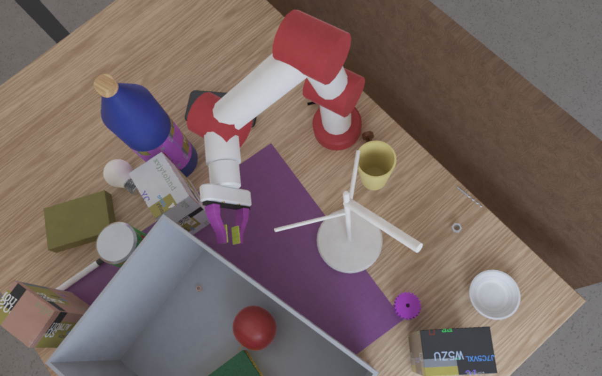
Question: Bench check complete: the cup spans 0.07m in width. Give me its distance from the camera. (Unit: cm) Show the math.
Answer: Physical size ~ 7.0 cm (given)
Opposite edges: (358, 164), (394, 166)
Size in pixels = sqrt((394 - 358)**2 + (166 - 164)**2) = 36 px
Focal length ~ 500 px
Depth = focal length * physical size / size in pixels = 500 * 7.0 / 36 = 97.2 cm
